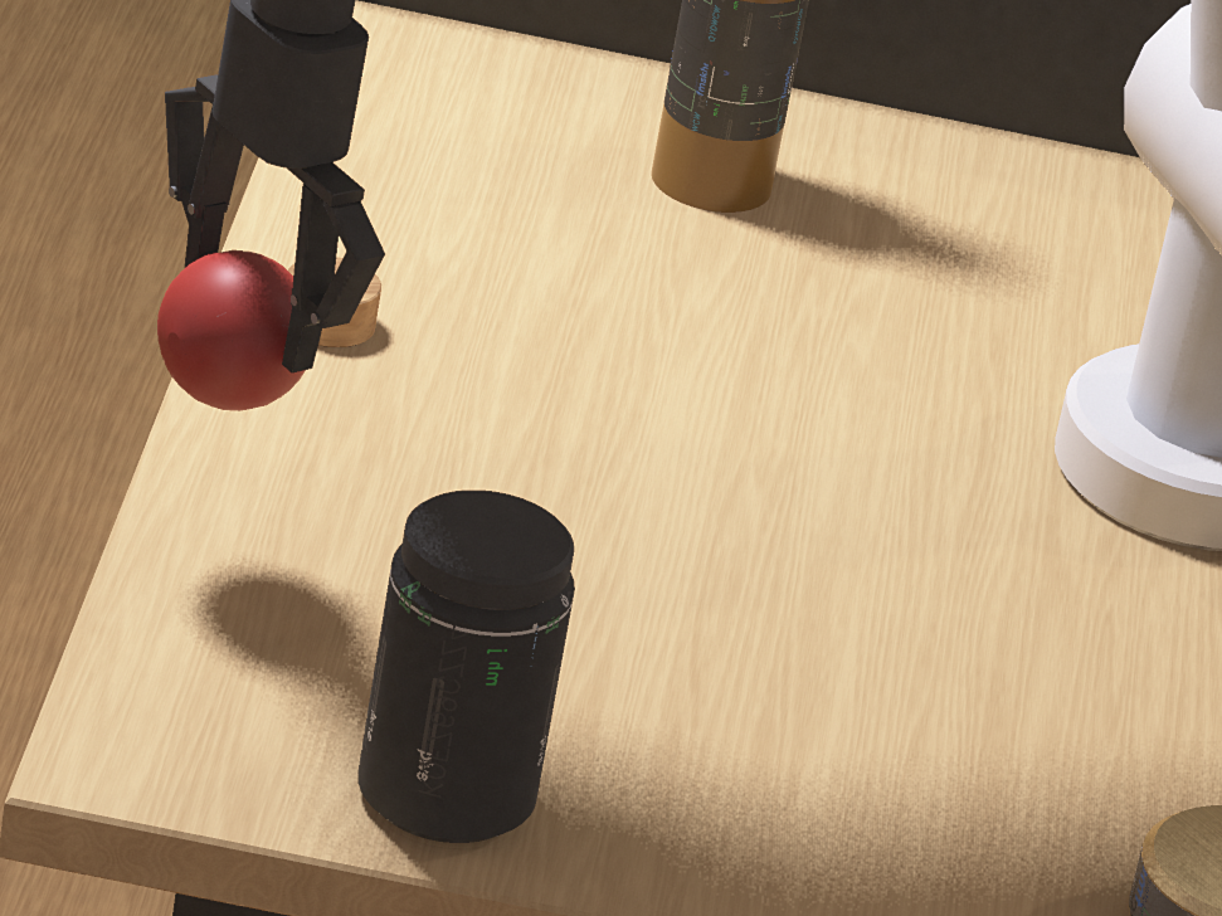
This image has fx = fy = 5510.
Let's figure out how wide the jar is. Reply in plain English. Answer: 0.07 metres wide.
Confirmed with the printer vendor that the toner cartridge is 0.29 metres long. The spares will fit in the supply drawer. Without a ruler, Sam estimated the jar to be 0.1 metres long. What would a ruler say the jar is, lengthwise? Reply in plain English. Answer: Looks like 0.14 metres.
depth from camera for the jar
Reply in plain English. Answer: I'd say 2.15 metres.
